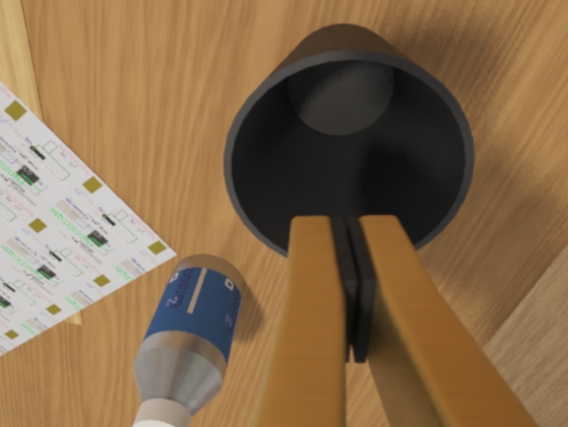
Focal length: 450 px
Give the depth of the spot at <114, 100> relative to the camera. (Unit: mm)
270
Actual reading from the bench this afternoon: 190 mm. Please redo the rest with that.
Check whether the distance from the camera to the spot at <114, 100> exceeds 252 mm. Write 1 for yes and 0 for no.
0
